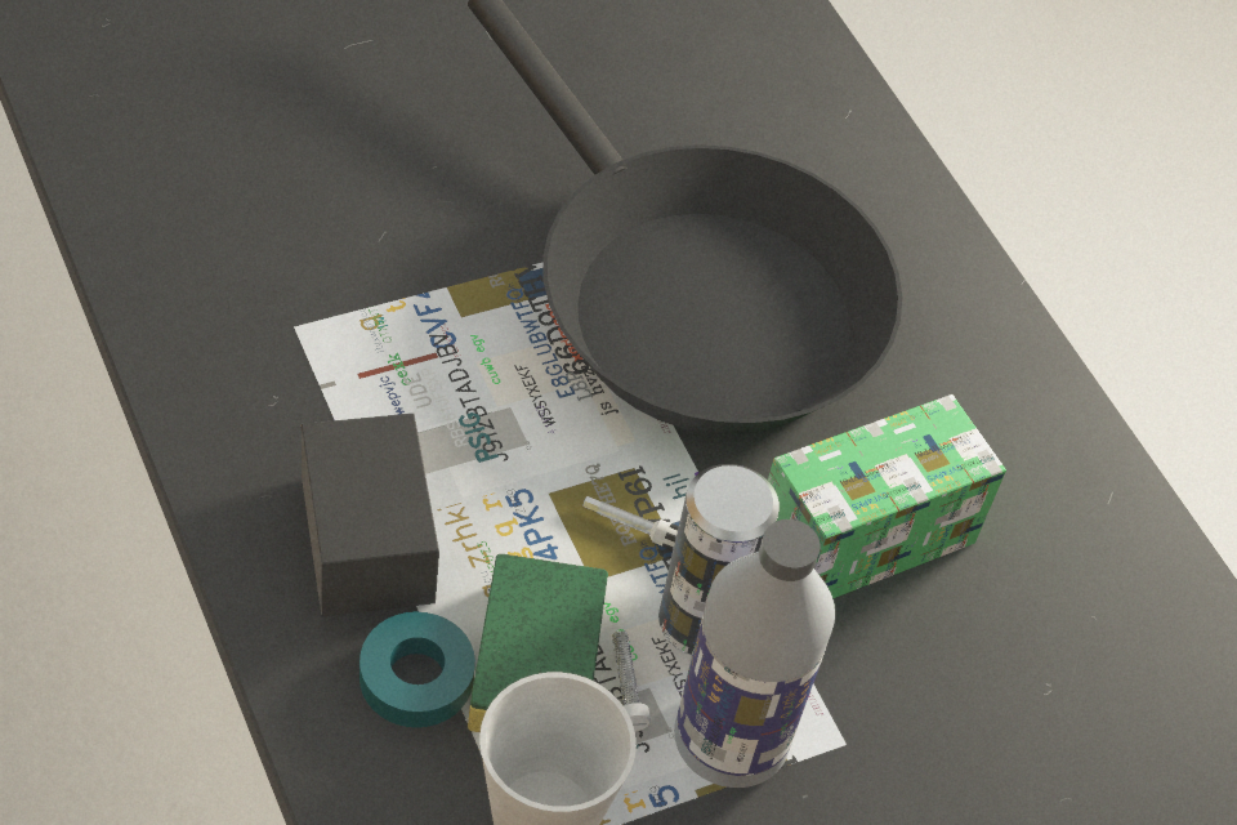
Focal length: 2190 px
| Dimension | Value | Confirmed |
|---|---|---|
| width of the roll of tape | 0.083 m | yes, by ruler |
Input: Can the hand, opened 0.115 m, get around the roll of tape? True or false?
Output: true
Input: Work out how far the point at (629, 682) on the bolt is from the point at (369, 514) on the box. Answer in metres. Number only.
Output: 0.23
